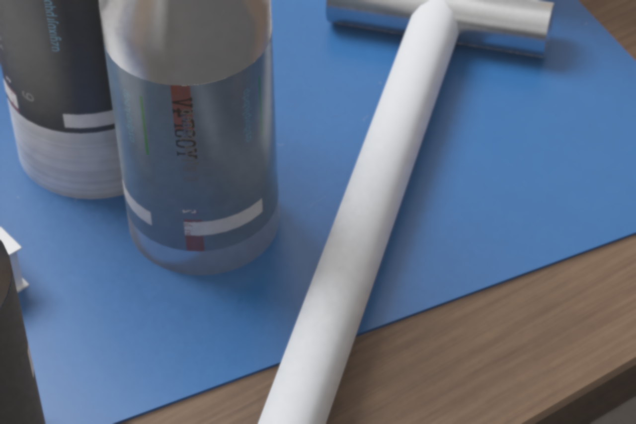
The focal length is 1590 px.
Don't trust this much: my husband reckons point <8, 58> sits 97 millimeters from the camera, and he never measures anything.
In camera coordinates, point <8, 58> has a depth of 680 millimeters.
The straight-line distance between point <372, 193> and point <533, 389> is 110 millimeters.
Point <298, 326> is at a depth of 639 millimeters.
